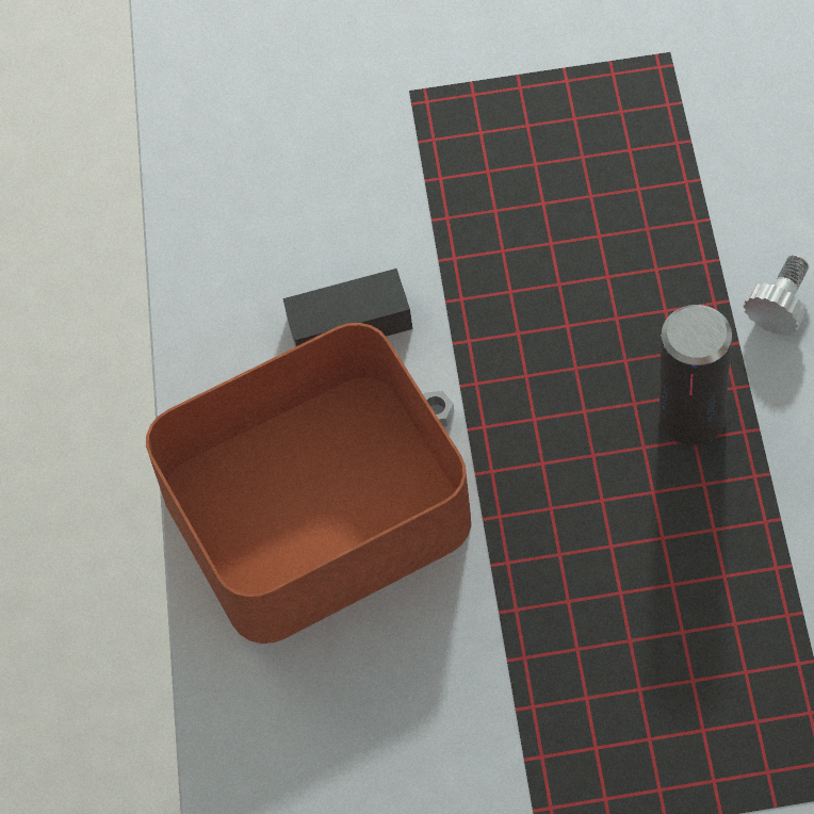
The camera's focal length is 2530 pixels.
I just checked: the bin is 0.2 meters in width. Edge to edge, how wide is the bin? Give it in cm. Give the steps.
True size = 20.0 cm, as given
Answer: 20.0 cm
